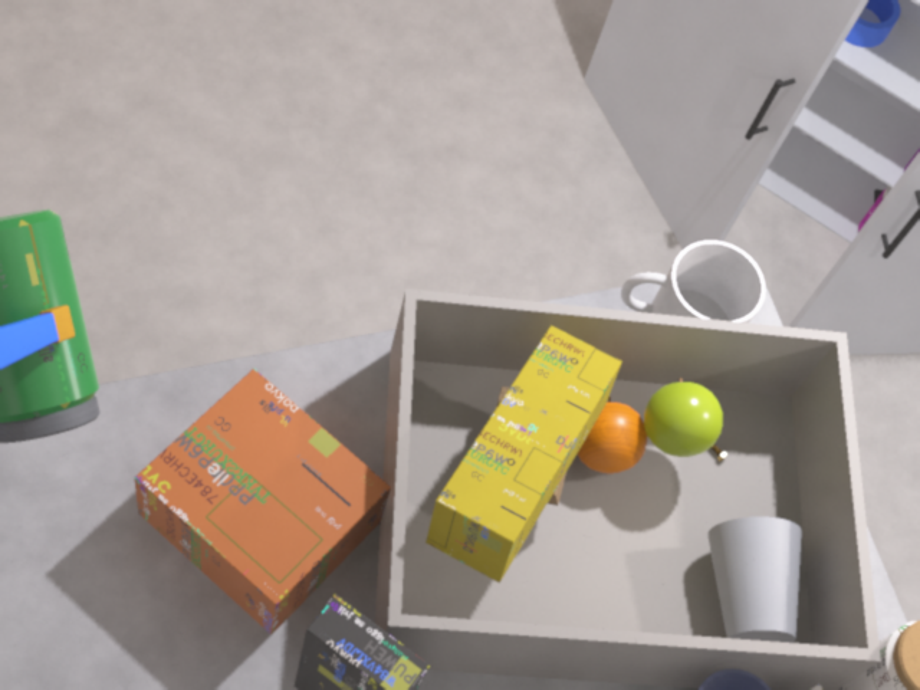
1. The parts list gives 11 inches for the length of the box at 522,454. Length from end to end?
11 inches
